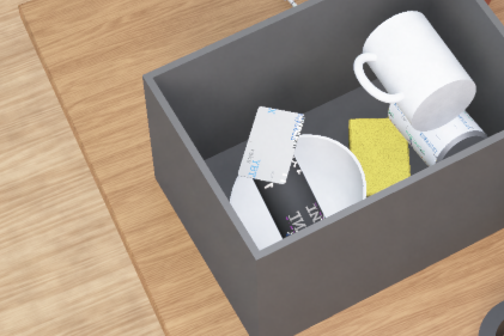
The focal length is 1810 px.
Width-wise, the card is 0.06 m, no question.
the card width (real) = 0.06 m
